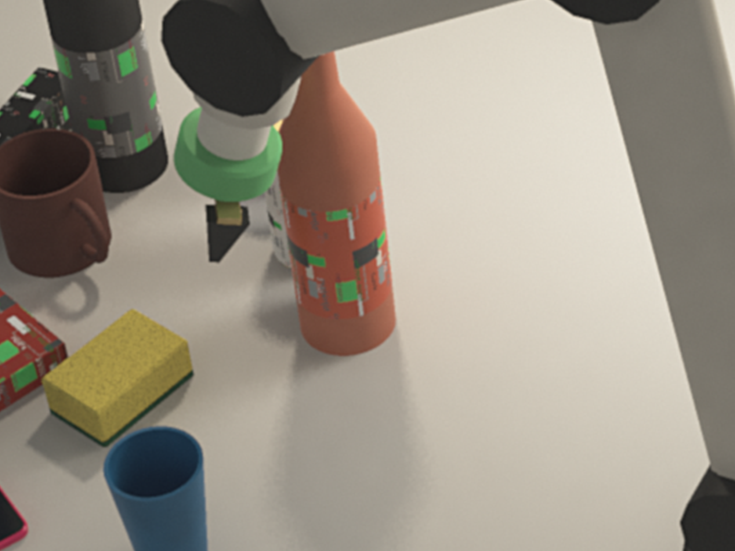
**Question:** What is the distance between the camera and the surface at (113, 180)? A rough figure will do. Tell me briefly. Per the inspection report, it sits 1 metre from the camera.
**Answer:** Depth: 1 metre.

